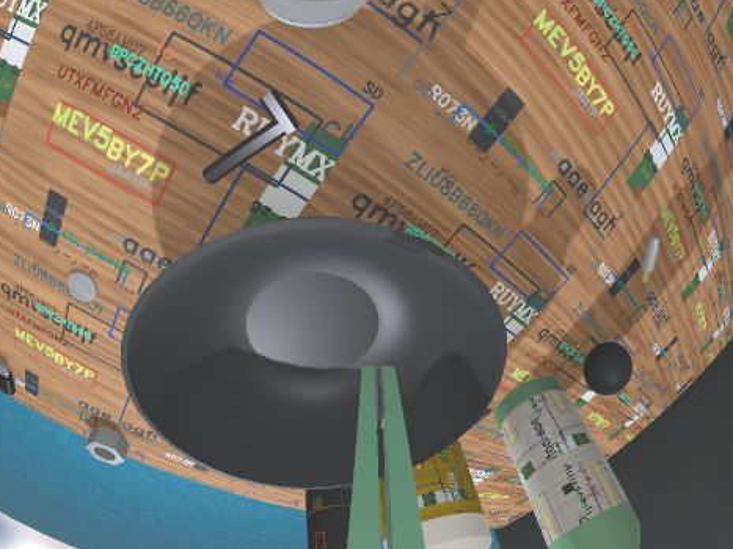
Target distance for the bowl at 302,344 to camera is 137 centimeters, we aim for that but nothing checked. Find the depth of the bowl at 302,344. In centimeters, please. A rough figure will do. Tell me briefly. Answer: The distance from the camera to the bowl at 302,344 is 21 centimeters.
